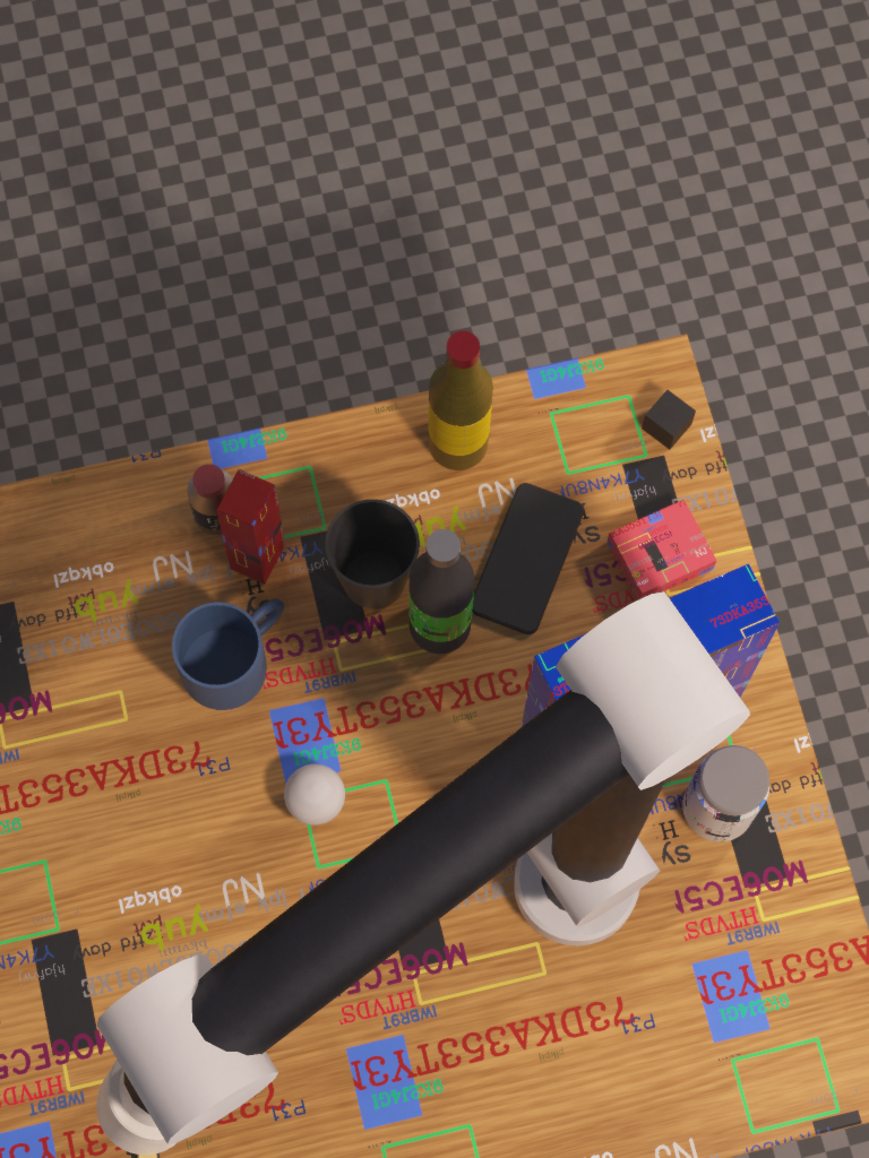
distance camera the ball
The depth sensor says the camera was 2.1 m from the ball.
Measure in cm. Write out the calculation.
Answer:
Depth = 210.0 cm, as given
Answer: 210.0 cm
